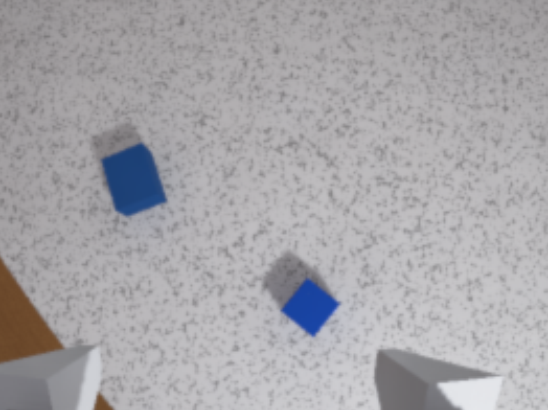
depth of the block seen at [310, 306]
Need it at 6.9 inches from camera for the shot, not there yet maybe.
14.4 inches

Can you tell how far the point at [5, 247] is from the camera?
16.6 inches

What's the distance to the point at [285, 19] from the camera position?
17.7 inches

